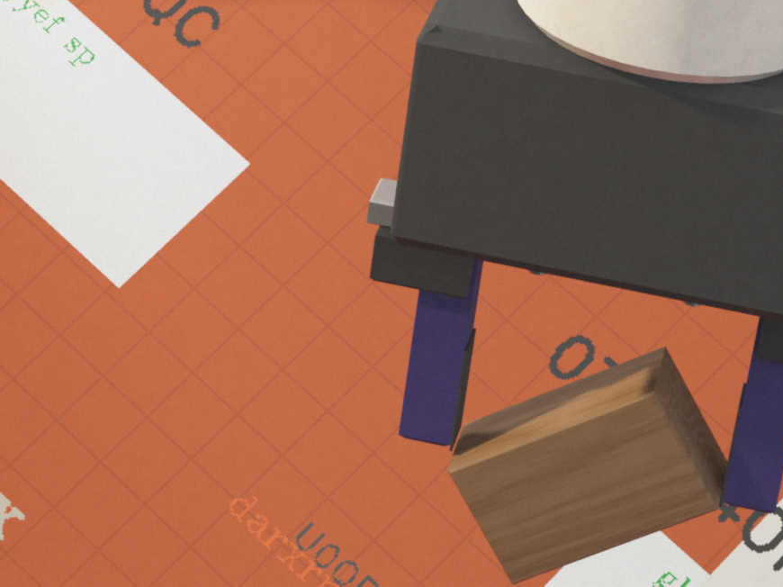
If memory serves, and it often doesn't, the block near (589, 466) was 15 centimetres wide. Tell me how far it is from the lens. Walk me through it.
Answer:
Actual size ≈ 3.9 cm
Endpoints: (557, 388), (618, 545)
Size in the image = √((618 − 557)² + (545 − 388)²) = 168 px
Focal length ≈ 3110 px
Depth = focal length × actual size ÷ size in the image = 3110 × 3.9 ÷ 168 = 72.2 cm
